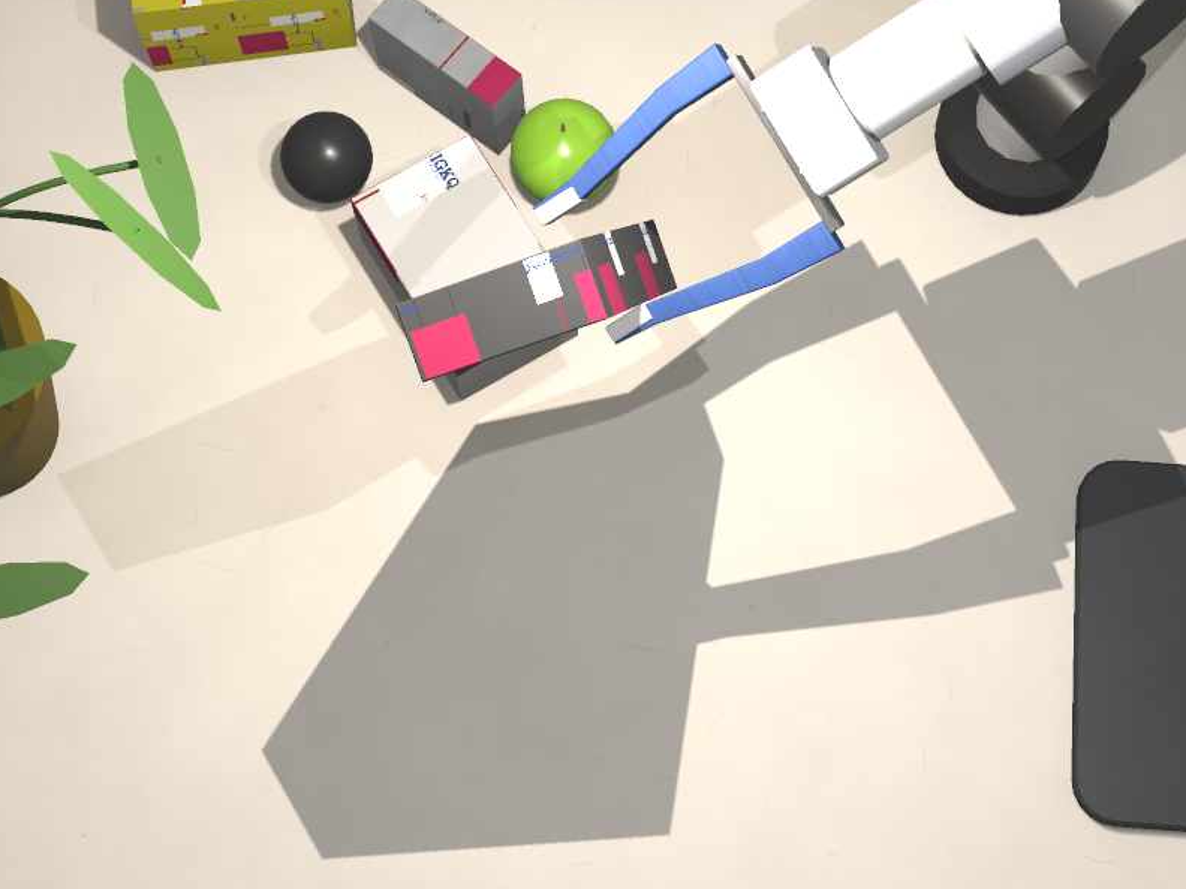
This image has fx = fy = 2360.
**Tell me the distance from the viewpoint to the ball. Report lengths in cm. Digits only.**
142.8

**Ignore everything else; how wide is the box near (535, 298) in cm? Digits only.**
3.7

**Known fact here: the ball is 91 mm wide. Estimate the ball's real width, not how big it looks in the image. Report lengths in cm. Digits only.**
9.1

